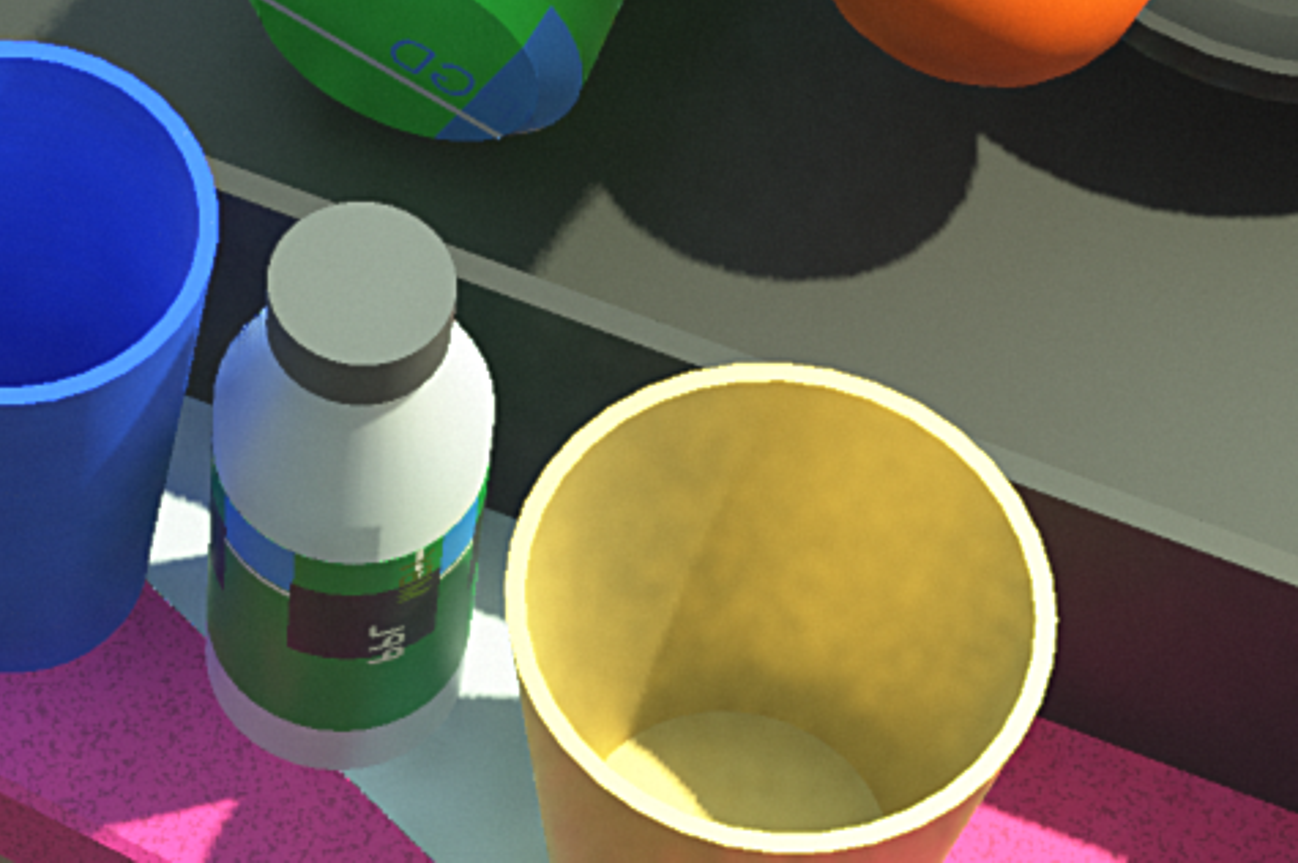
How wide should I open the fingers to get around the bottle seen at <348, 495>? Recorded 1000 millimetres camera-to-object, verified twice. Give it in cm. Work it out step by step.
Depth = 100.0 cm (as stated)
Edge pixels: (212, 478), (485, 494)
Apparent size = sqrt((485 - 212)^2 + (494 - 478)^2) = 273 px
Focal length: about 6420 px
True size = depth * apparent size / focal length = 100.0 * 273 / 6420 = 4.3 cm
